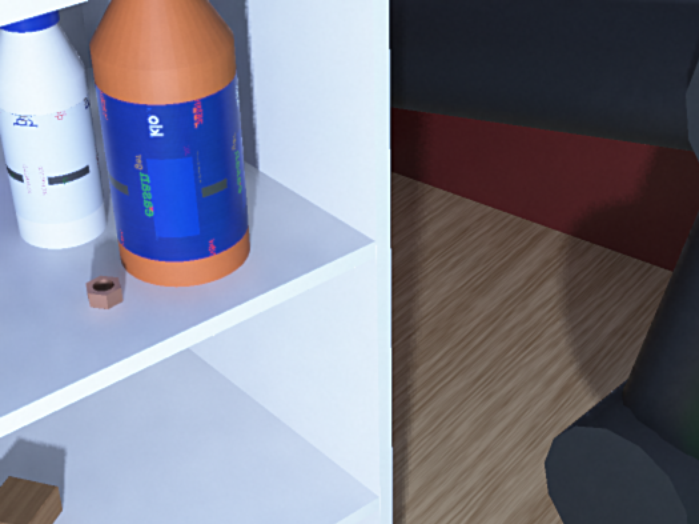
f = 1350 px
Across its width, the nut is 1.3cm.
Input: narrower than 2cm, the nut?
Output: yes
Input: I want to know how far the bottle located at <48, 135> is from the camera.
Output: about 54.6cm
